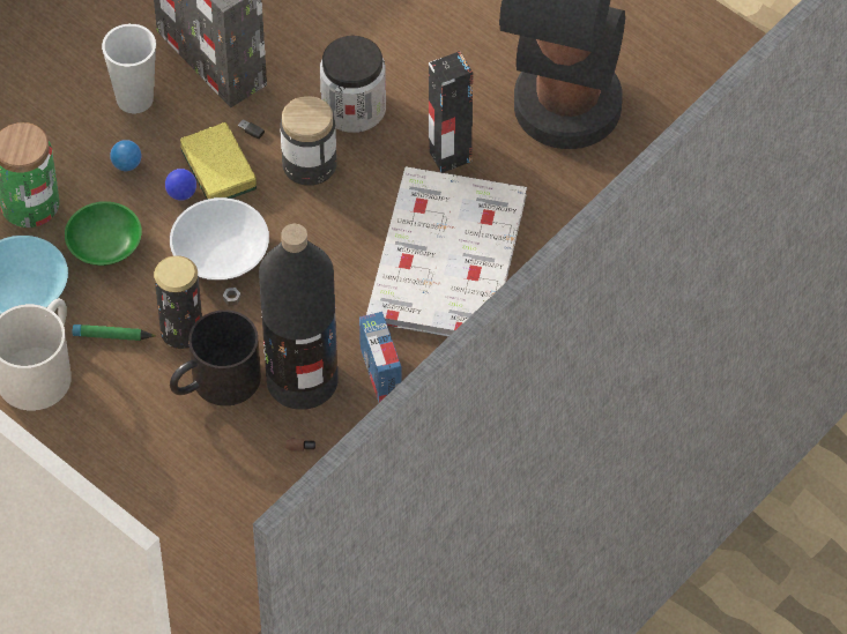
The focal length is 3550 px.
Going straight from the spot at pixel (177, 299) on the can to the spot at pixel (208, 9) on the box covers 40 cm.
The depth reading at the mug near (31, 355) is 436 cm.
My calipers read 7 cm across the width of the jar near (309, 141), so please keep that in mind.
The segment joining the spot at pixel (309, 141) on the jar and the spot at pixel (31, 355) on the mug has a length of 45 cm.
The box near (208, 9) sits 460 cm from the camera.
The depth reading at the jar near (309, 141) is 456 cm.
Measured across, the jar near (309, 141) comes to 7 cm.
